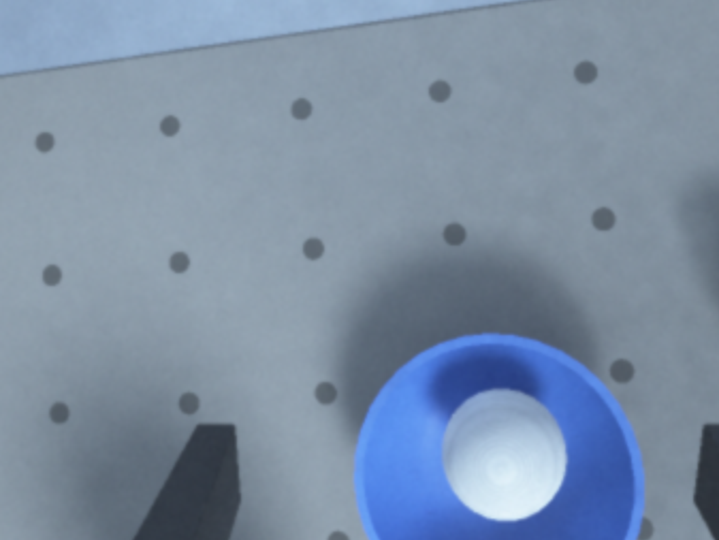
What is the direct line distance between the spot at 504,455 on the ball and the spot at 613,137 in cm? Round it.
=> ~12 centimeters
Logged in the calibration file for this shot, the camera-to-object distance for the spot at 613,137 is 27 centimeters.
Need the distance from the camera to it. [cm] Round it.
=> 27 centimeters
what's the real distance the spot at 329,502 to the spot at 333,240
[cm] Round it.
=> ~10 centimeters
